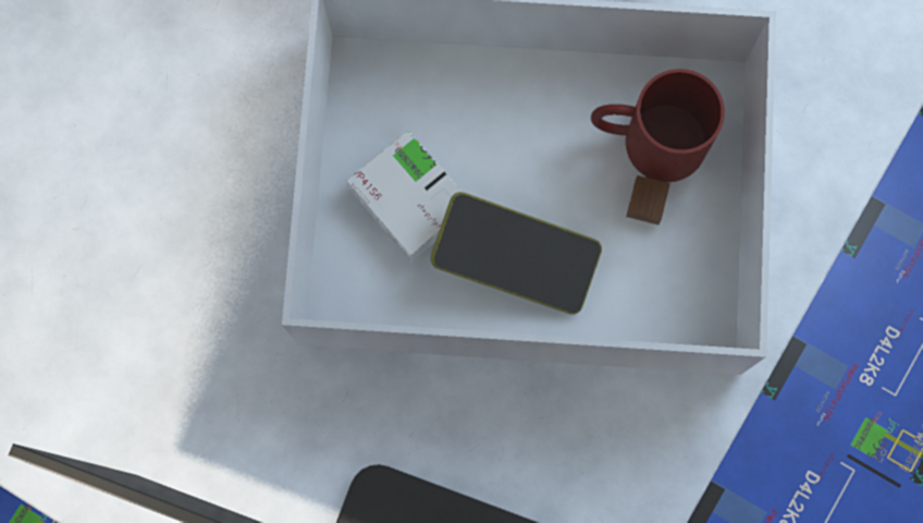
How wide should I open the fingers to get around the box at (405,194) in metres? 0.08
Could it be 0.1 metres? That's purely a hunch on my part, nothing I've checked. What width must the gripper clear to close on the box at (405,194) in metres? 0.08
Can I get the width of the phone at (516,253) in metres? 0.07
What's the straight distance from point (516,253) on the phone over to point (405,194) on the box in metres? 0.11
